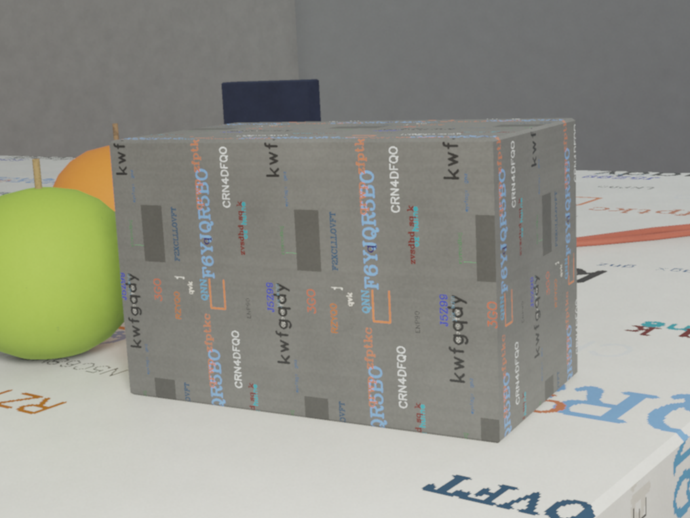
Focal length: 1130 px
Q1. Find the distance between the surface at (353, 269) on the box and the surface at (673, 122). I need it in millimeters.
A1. Around 4121 mm, point to point.

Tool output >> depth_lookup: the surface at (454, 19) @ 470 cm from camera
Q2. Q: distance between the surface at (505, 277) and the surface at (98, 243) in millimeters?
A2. 150 mm

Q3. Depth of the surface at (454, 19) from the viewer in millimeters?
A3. 4700 mm, as you mentioned.

